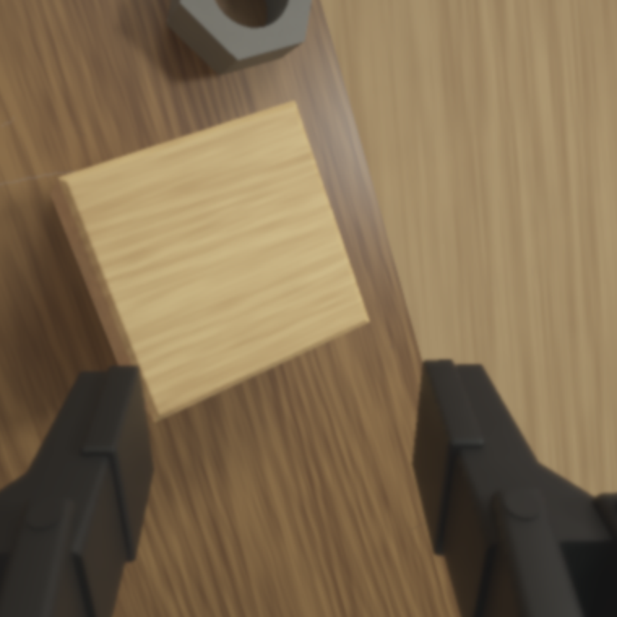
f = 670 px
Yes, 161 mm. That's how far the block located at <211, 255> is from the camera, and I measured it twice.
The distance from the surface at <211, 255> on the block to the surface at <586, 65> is 204 mm.
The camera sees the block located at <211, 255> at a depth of 161 mm.
